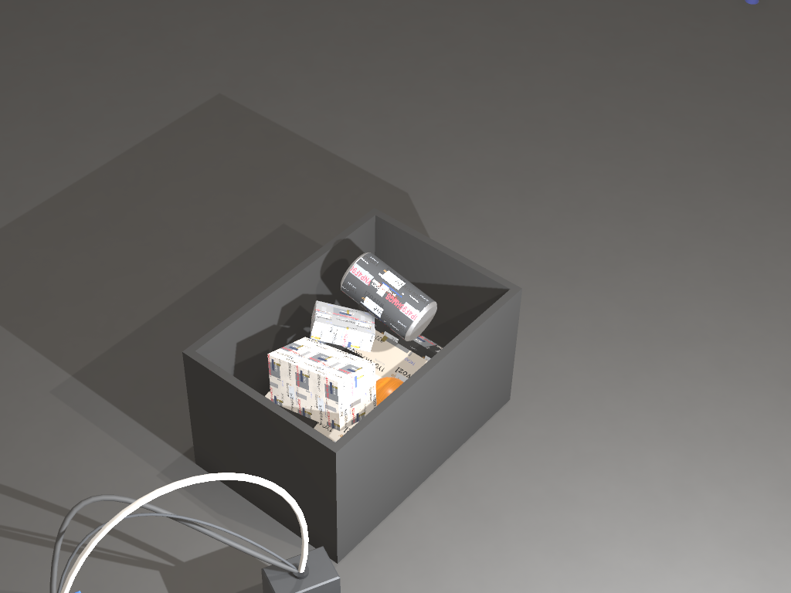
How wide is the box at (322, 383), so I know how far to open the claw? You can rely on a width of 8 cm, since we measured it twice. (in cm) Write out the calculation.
Real size ≈ 8.0 cm, as given
So the width is 8.0 cm.
